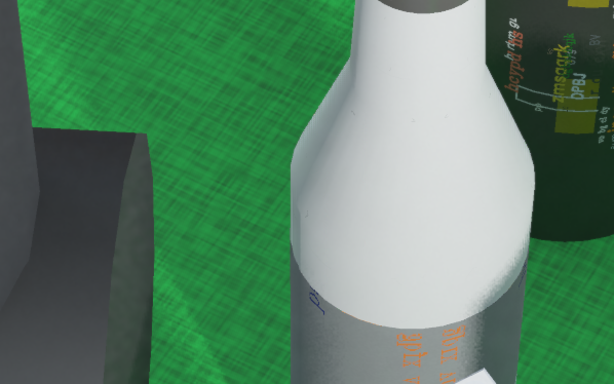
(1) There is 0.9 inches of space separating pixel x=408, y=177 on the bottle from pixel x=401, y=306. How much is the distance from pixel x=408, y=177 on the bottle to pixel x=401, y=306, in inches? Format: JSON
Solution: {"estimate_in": 0.9}
